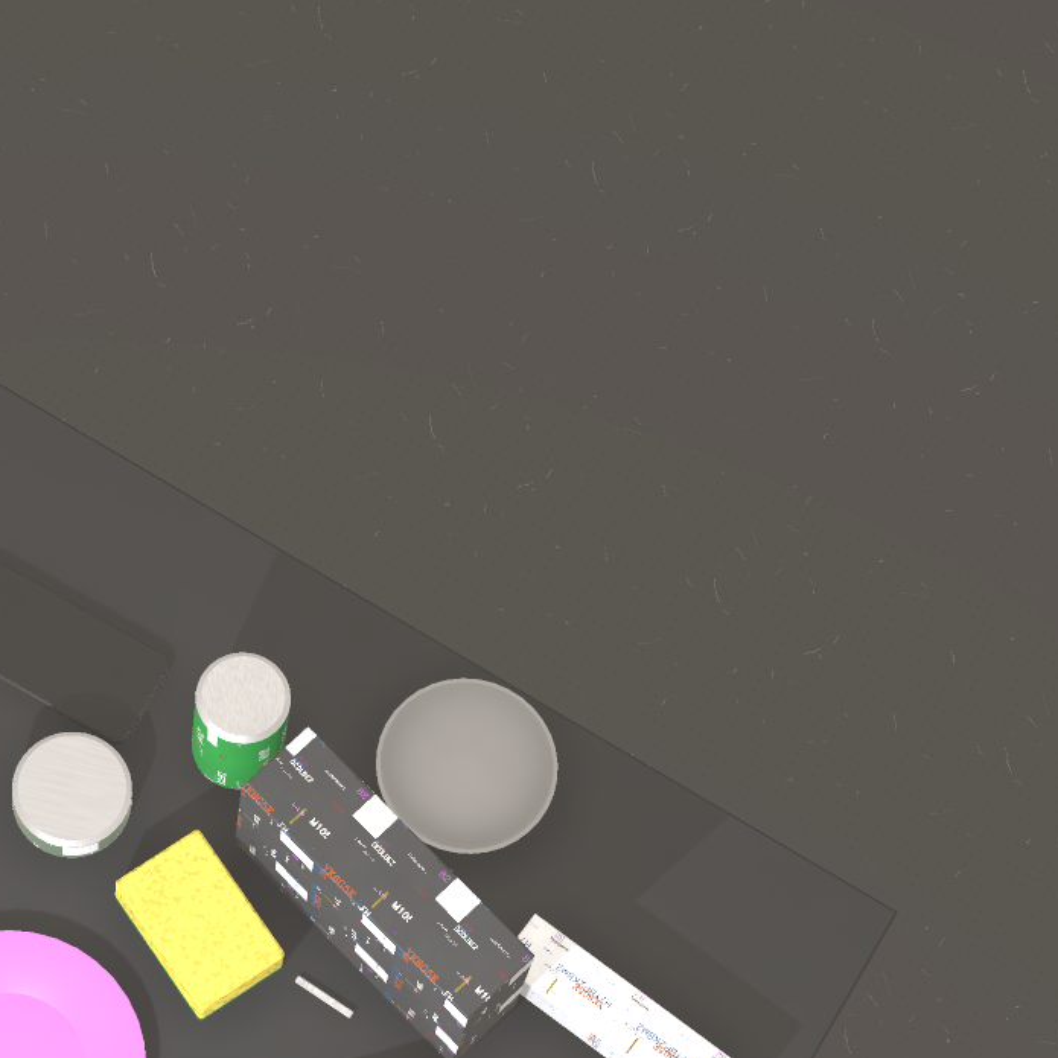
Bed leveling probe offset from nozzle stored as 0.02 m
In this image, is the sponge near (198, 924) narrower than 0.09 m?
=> yes
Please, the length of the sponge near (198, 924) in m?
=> 0.11 m
